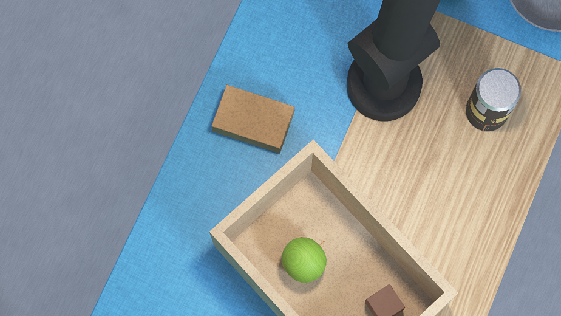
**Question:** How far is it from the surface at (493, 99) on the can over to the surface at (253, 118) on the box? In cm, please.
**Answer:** Approximately 36 cm.

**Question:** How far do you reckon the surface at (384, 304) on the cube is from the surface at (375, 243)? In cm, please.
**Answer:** The distance is about 11 cm.

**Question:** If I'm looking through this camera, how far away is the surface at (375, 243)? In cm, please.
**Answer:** 192 cm.

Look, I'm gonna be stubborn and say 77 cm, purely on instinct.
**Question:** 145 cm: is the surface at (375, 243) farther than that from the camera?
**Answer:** yes

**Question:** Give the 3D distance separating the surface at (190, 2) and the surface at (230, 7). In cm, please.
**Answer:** Just about 9 cm.

